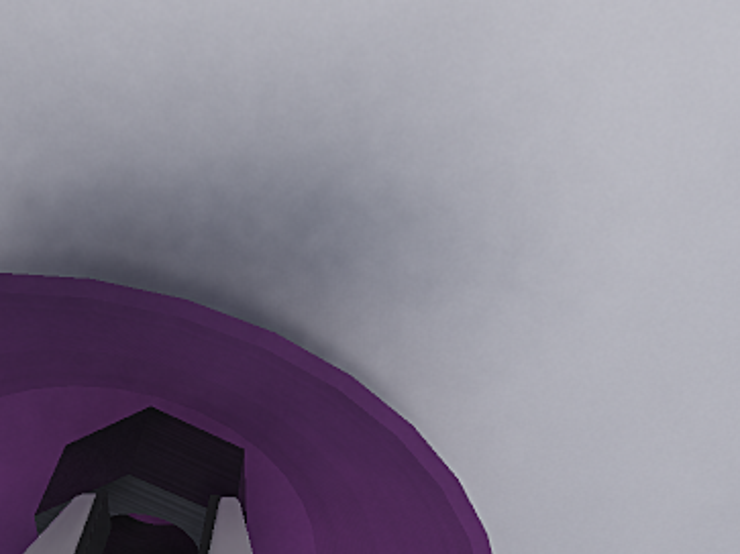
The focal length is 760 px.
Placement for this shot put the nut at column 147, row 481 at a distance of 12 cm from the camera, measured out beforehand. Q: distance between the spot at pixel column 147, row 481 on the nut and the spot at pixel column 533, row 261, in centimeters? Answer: 7.2 cm
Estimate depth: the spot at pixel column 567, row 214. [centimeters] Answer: 12.5 cm
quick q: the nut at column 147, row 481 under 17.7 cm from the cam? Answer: yes
